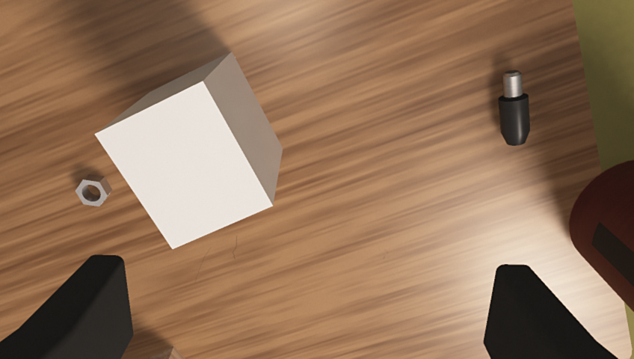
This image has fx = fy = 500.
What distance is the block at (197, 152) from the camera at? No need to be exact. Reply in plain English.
Roughly 21 centimeters from the viewpoint.

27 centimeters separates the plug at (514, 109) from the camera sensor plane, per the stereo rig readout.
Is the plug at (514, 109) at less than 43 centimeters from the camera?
yes

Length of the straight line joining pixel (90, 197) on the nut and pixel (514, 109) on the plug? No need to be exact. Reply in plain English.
It comes to 25 centimeters.

